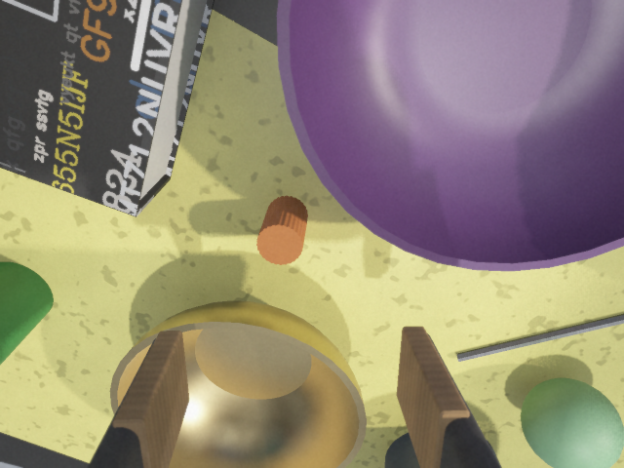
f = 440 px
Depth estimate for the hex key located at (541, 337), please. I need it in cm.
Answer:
19.4 cm
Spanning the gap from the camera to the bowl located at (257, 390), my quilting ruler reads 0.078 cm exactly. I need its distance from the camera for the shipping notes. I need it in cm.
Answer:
0.078 cm can't be right. It looks like about 22.1 cm.
